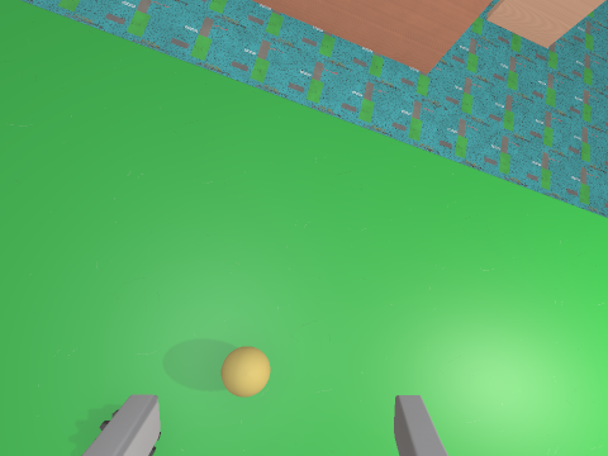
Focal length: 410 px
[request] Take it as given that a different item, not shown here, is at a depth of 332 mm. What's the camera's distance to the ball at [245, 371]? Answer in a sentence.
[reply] The range from the camera to the ball at [245, 371] is 382 mm.
